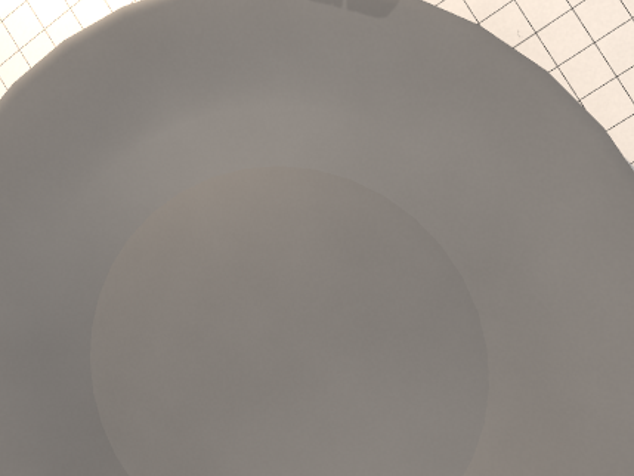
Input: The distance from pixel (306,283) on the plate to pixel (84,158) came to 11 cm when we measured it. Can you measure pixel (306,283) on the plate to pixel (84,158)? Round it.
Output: Based on your figure, 11 cm.
